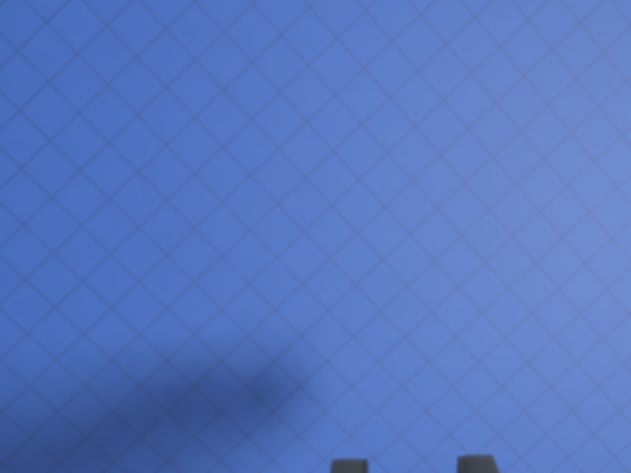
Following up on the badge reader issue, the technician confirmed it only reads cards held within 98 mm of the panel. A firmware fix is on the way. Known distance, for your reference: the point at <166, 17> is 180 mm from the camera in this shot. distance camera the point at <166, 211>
approximately 185 mm
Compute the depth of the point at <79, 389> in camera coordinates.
approximately 190 mm
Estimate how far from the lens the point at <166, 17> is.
180 mm
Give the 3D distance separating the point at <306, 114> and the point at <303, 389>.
approximately 68 mm
